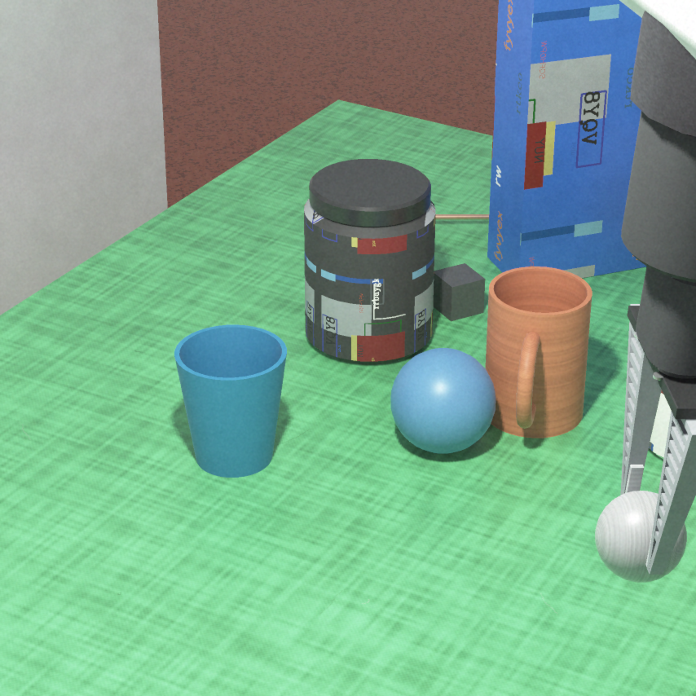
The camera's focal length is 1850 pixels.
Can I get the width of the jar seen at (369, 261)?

Around 8.7 cm across.

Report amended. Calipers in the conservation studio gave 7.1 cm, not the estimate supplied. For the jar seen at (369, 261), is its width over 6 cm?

yep

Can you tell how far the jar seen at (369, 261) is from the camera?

The depth is 100.4 cm.

